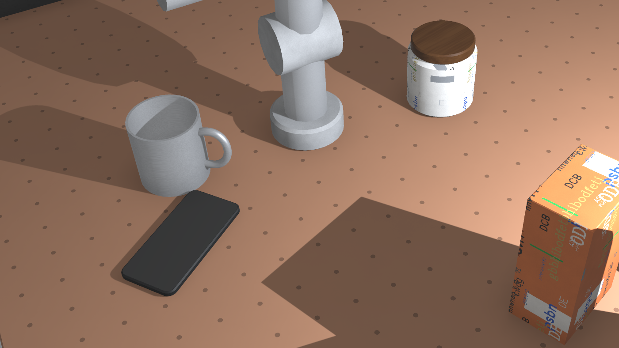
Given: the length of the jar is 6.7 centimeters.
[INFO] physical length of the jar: 6.7 centimeters
